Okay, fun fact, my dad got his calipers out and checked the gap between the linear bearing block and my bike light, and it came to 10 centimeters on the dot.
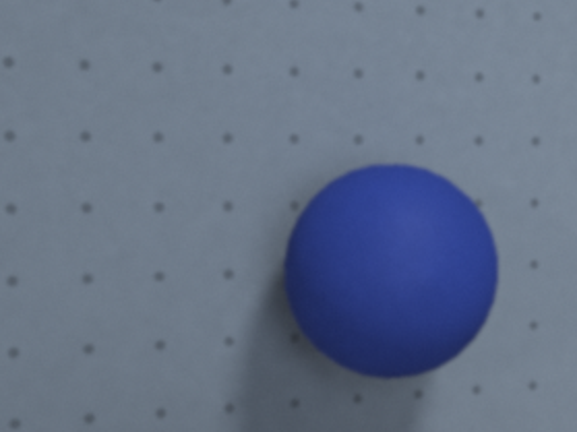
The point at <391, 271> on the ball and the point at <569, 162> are 7 centimeters apart.
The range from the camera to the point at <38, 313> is 22 centimeters.
